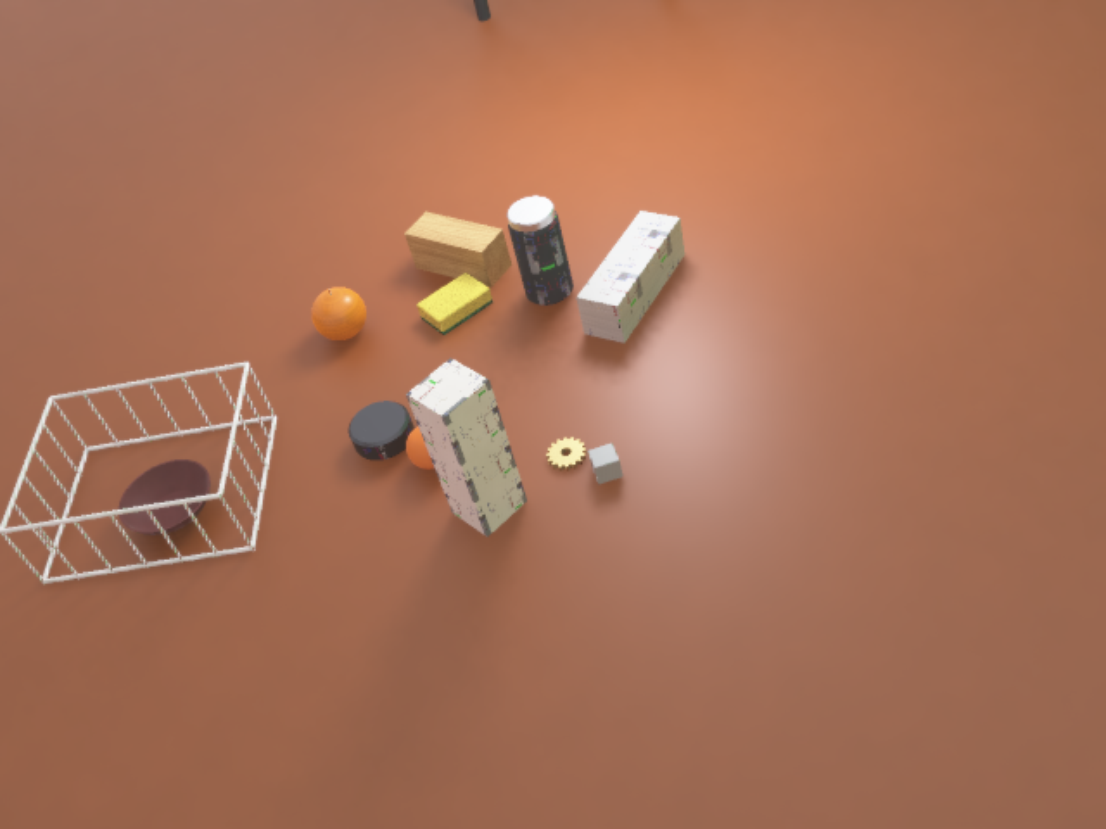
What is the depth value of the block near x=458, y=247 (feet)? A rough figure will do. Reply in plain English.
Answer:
The block near x=458, y=247 is at a depth of 6 ft.
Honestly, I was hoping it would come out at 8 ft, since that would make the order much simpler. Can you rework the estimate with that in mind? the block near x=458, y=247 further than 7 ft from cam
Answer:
no
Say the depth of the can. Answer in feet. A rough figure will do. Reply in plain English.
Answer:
The z-distance from the camera to the can is 5 ft.
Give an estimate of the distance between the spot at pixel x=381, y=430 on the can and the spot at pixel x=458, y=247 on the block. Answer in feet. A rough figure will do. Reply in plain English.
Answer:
From the spot at pixel x=381, y=430 on the can to the spot at pixel x=458, y=247 on the block it is 1 ft.
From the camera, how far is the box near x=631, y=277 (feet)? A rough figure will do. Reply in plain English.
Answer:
The box near x=631, y=277 is at a depth of 5 ft.
